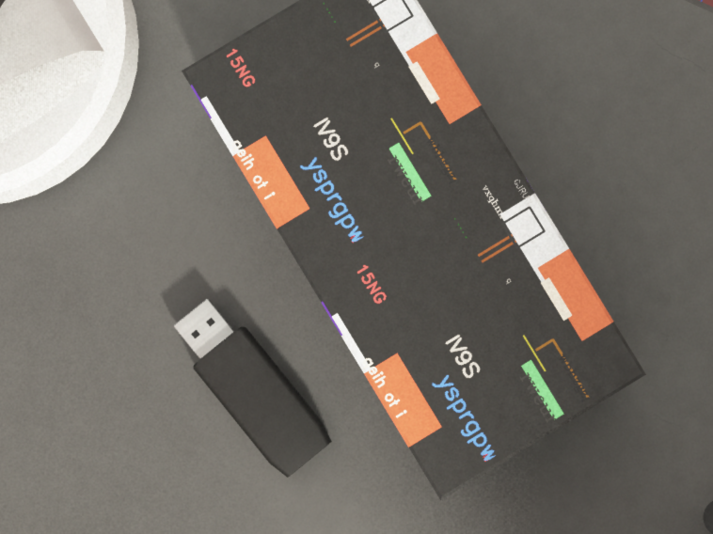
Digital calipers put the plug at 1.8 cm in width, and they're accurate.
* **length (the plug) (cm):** 5.2
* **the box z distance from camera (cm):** 61.8
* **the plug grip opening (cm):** 1.8
